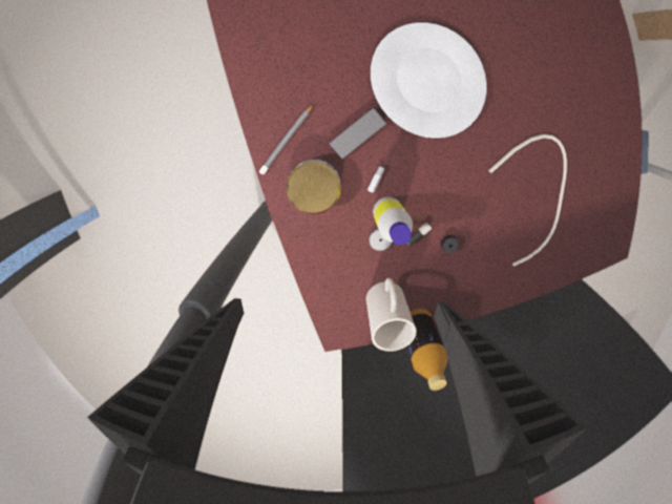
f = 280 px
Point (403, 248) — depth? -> About 498 millimeters
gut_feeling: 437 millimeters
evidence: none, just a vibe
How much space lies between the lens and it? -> About 498 millimeters
